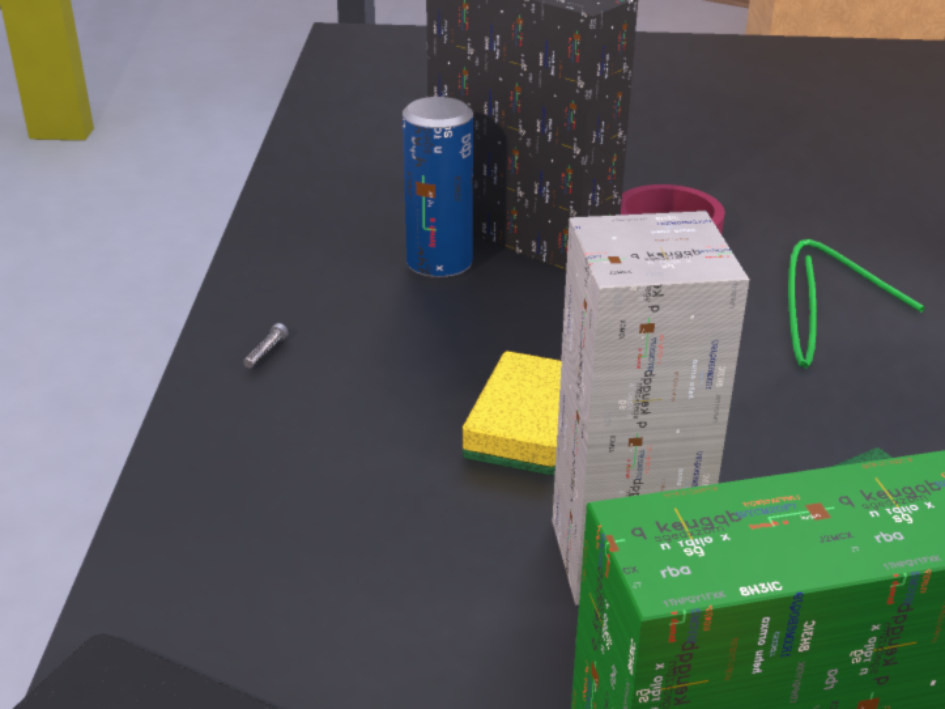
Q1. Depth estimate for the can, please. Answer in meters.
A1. Approx. 0.926 meters.

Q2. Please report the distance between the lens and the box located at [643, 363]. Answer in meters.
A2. Approx. 0.593 meters.

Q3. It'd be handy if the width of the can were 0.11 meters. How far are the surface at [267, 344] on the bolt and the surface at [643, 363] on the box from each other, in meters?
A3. Approx. 0.371 meters.

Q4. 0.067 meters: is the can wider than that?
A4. Nope.

